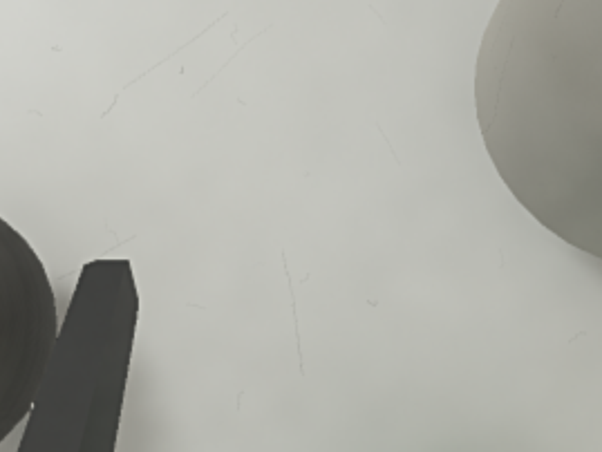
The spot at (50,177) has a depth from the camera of 215 mm.
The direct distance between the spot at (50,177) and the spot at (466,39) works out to 108 mm.
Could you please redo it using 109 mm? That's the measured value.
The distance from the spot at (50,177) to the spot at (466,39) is 109 mm.
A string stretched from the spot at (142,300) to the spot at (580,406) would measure 105 mm.
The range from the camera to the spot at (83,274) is 120 mm.
